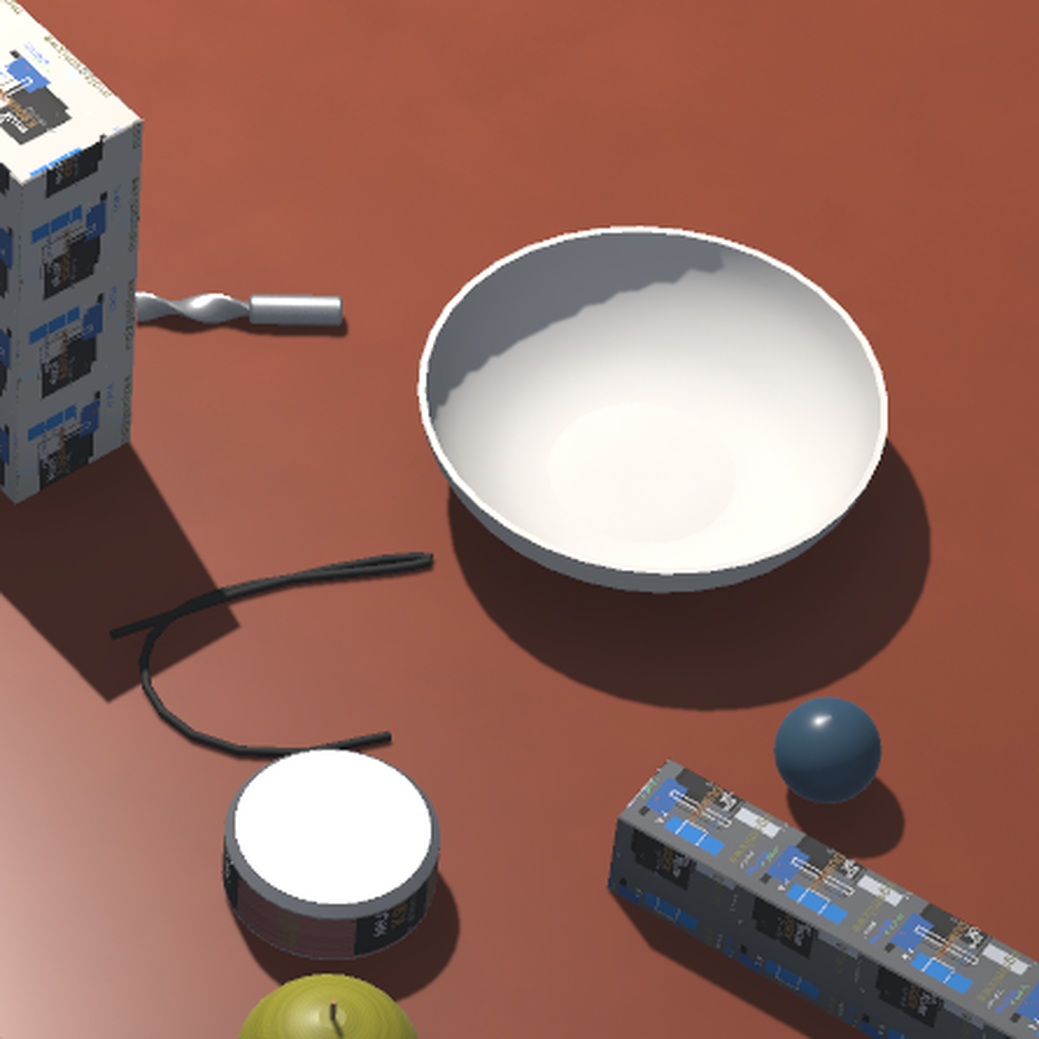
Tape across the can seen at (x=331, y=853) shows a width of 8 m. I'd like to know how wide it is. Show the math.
8 m can't be right, so I'll go by the picture.
Distance from the camera ≈ 233.0 cm
Edge pixels: (225, 847), (437, 861)
Span in the image = √((437 - 225)² + (861 - 847)²) = 212 px
Focal length ≈ 5950 px
Physical span = distance from the camera × span in the image / focal length = 233.0 × 212 / 5950 = 8.3 cm
